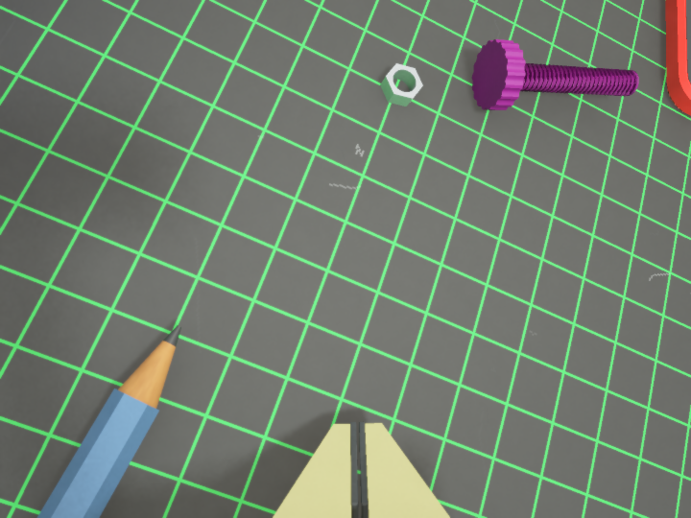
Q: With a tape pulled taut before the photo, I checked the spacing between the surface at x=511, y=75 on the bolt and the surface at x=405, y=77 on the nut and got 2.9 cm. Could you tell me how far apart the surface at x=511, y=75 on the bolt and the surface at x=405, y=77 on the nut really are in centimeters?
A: 2.9 centimeters
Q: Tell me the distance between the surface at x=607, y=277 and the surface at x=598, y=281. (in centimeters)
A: 0.4 centimeters
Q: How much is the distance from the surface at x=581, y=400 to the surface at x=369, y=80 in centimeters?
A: 10.6 centimeters
